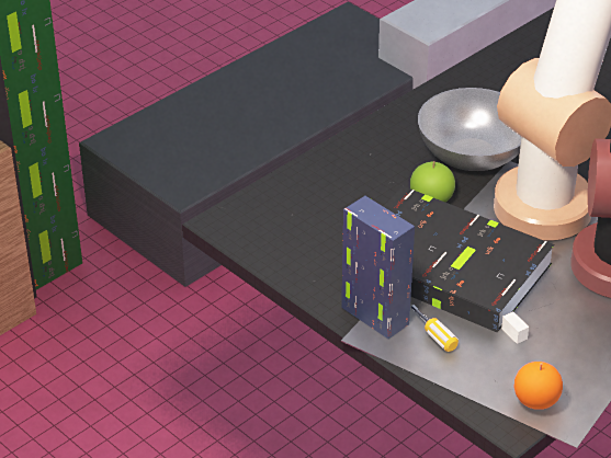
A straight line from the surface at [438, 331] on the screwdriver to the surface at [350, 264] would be 0.14 m long.
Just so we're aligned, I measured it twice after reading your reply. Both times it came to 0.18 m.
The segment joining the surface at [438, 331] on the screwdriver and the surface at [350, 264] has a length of 0.18 m.
